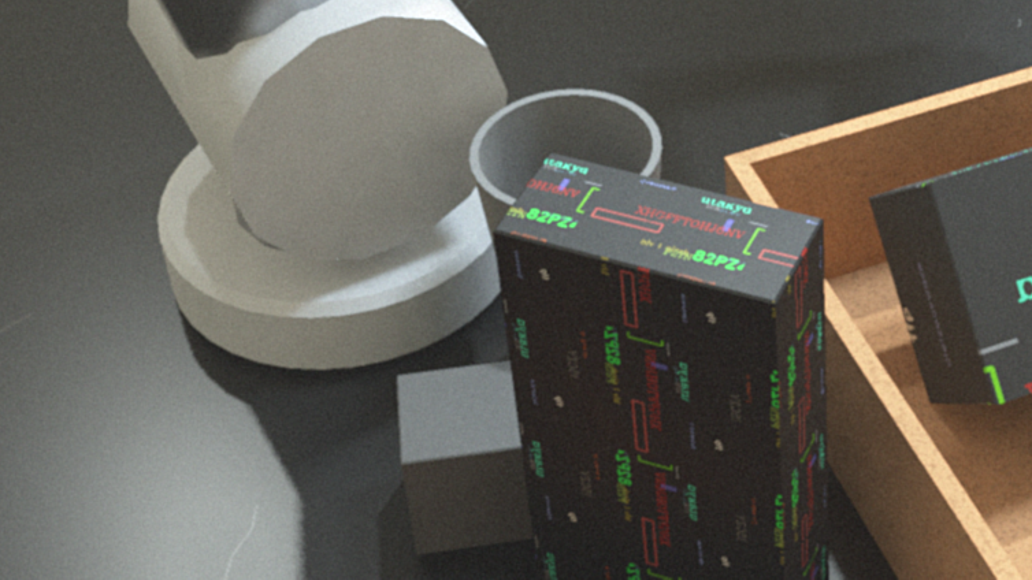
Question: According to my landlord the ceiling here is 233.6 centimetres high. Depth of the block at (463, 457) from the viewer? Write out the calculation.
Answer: True size ≈ 4.0 cm
Edge pixels: (401, 465), (520, 450)
Size in pixels = √((520 - 401)² + (465 - 450)²) = 120 px
Focal length ≈ 2360 px
Distance from the camera = focal length · true size / size in pixels = 2360 · 4.0 / 120 = 78.7 cm
